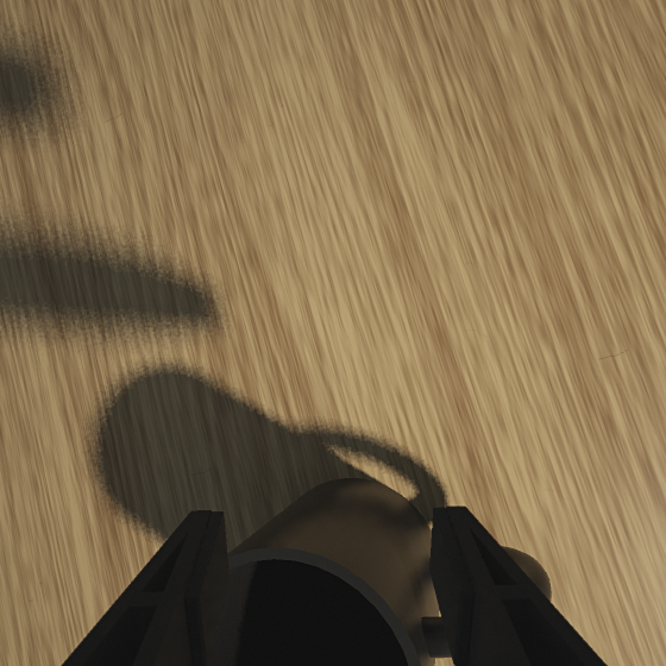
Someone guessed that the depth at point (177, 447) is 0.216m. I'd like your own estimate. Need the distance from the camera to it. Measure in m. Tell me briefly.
Maybe 0.25m.
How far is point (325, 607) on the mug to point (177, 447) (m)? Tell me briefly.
Roughly 0.097m.
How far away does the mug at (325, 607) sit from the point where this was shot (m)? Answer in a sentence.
It's roughly 0.224m from the lens.
